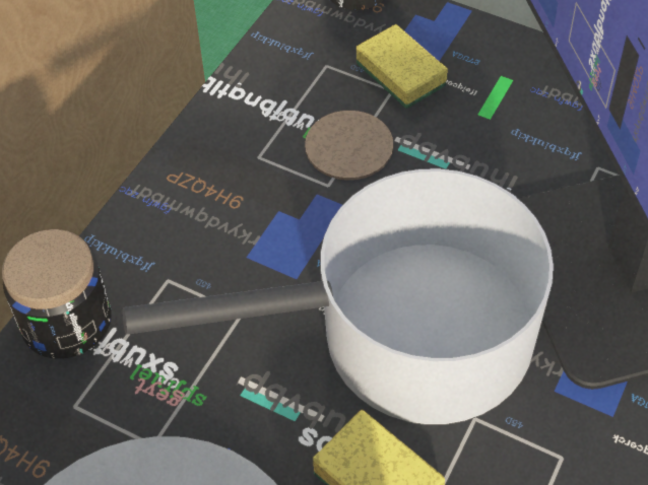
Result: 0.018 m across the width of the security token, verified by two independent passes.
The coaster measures 0.09 m across.
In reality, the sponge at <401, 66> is 0.06 m wide.
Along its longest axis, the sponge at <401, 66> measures 0.09 m.
